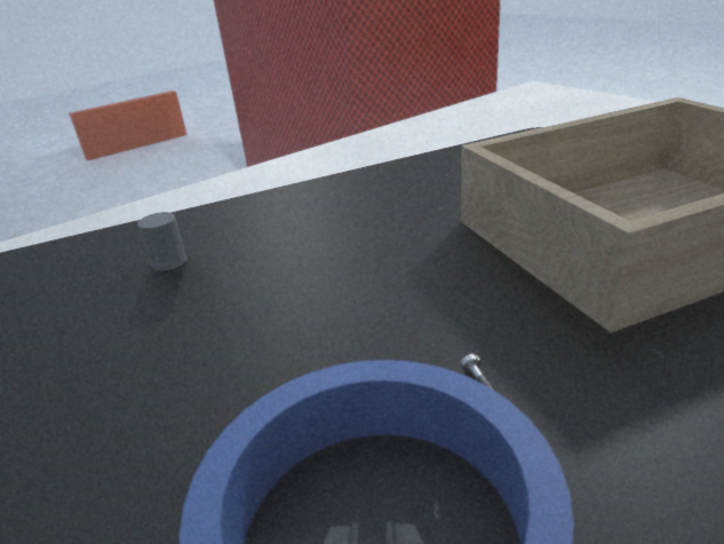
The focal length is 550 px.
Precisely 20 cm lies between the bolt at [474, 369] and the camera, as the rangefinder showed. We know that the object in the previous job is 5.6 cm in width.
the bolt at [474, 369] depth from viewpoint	20 cm
